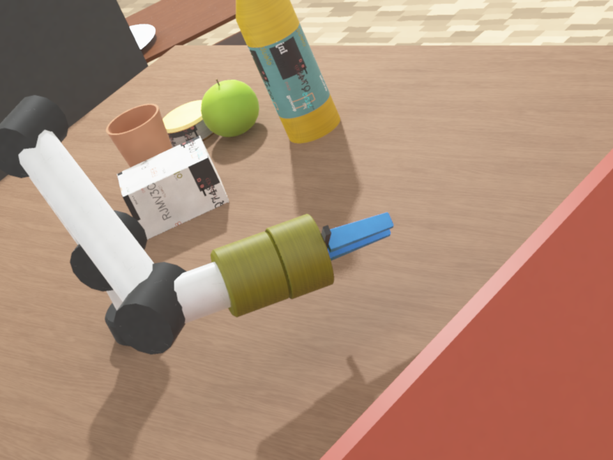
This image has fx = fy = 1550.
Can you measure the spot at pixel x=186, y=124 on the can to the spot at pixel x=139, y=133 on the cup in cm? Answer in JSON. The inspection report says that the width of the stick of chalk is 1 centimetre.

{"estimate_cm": 14}

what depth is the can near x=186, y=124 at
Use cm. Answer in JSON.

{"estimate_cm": 222}

